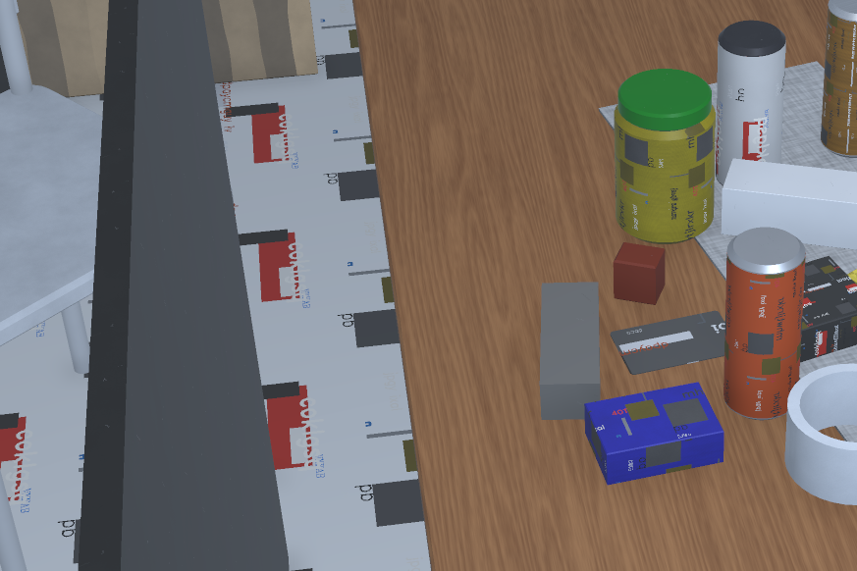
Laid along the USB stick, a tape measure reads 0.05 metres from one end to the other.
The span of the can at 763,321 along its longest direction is 0.14 metres.
